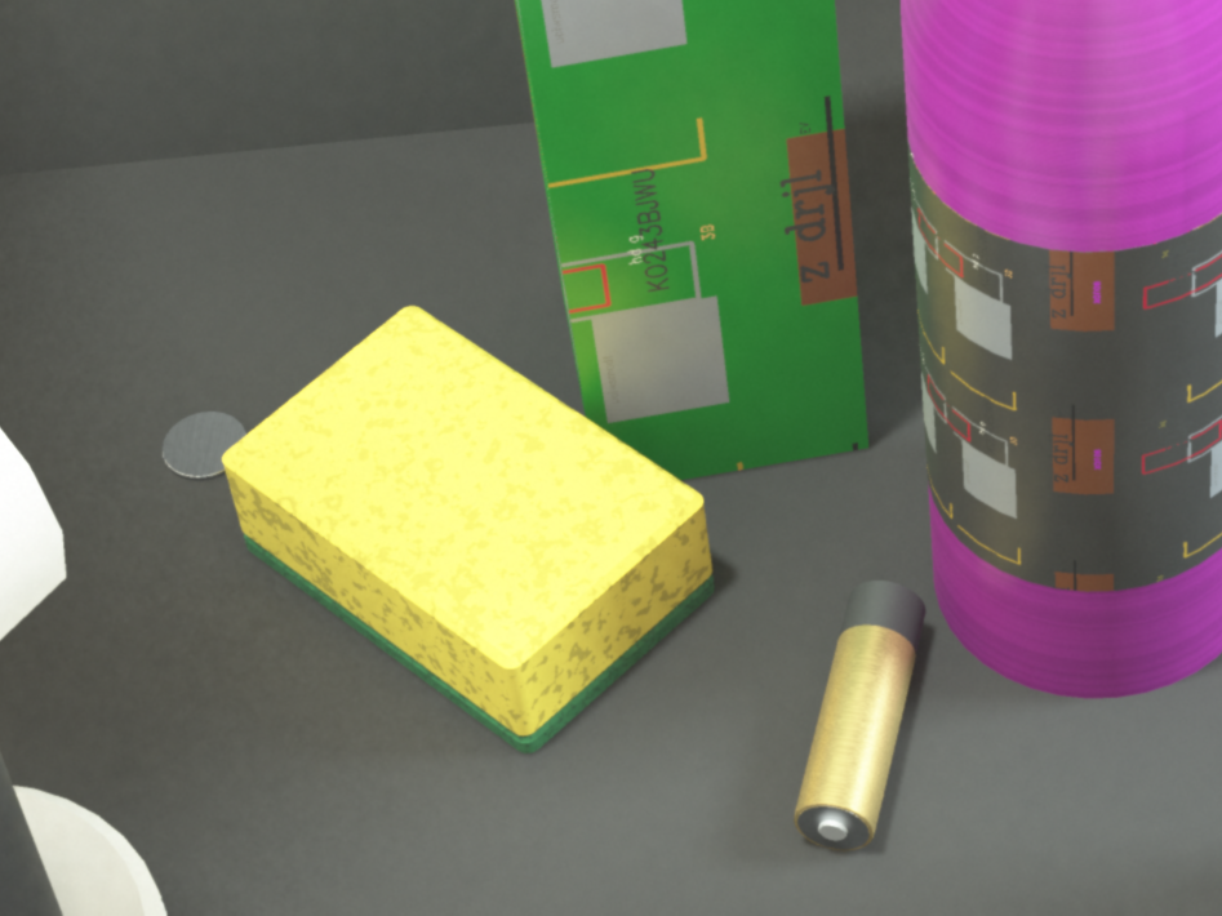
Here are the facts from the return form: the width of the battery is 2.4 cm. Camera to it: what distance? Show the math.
Actual size ≈ 2.4 cm (given)
Edges: (823, 705), (898, 724)
Size in pixels = sqrt((898 - 823)^2 + (724 - 705)^2) = 77 px
Focal length ≈ 3650 px
Depth = focal length * actual size / size in pixels = 3650 * 2.4 / 77 = 113.8 cm
